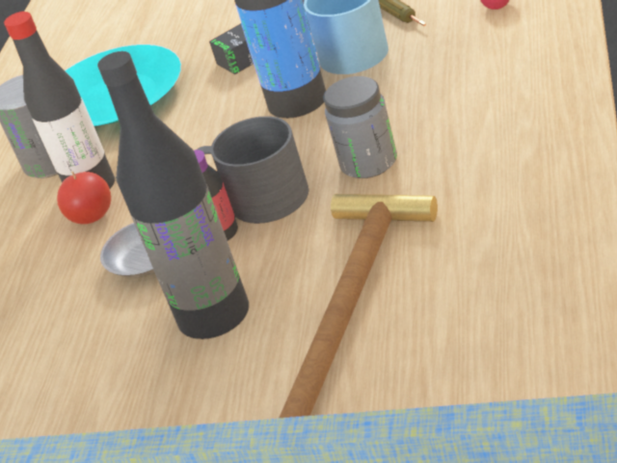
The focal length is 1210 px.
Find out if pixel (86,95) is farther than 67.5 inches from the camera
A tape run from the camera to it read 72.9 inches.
Yes.
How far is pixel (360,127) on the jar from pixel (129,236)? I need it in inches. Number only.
12.7
